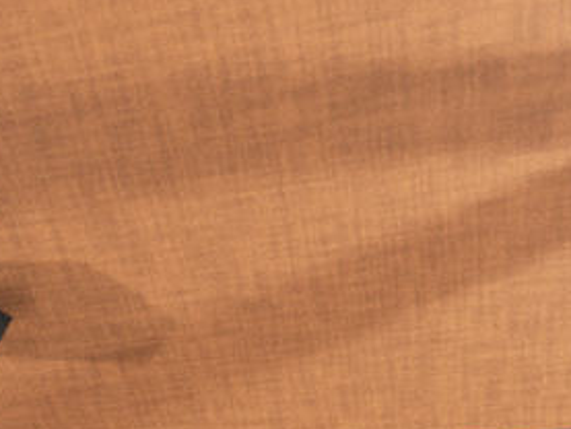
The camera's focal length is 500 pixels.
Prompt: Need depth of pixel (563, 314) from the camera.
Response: ~322 millimetres

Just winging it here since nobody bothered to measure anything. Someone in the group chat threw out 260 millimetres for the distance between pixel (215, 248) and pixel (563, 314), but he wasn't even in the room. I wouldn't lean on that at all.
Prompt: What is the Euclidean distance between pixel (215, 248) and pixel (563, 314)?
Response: ~239 millimetres

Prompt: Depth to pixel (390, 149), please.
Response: ~310 millimetres

